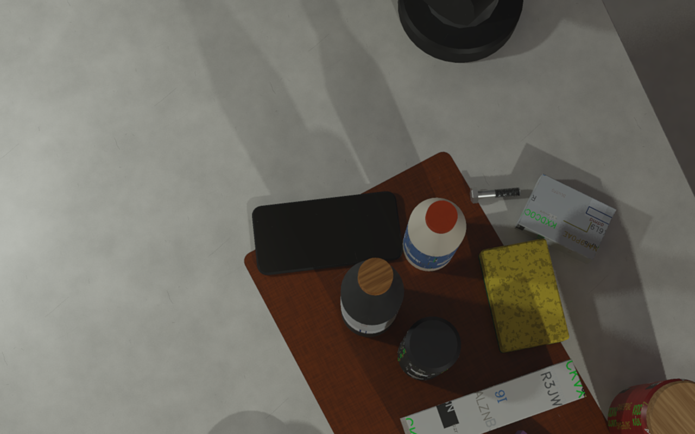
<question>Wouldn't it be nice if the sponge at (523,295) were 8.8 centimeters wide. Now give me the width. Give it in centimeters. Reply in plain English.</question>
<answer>The sponge at (523,295): about 7.5 centimeters.</answer>
